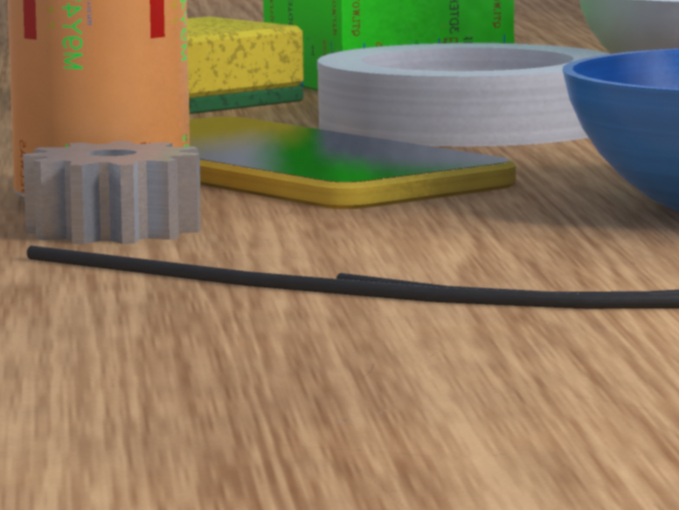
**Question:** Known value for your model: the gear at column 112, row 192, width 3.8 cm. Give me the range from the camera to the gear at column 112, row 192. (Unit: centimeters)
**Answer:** 66.6 cm

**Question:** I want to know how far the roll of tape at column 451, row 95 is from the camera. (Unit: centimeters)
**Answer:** 81 cm

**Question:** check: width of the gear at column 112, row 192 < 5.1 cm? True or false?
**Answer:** true

